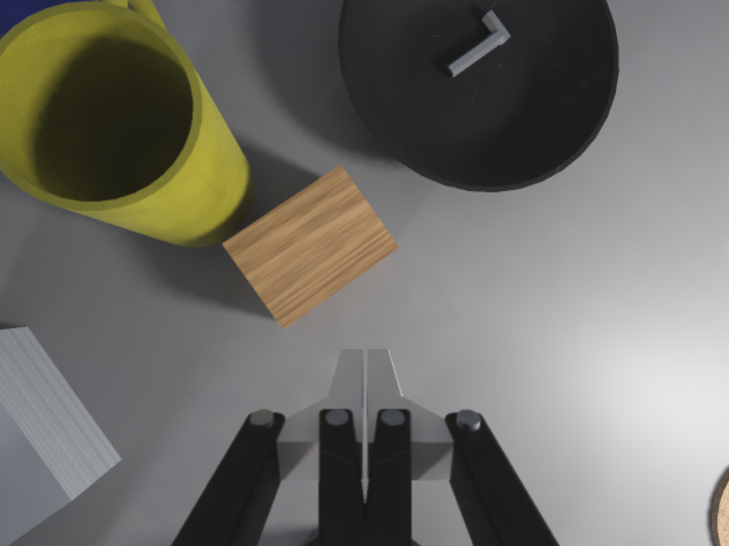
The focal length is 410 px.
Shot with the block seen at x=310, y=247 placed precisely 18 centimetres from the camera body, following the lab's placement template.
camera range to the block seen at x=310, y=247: 18 centimetres.
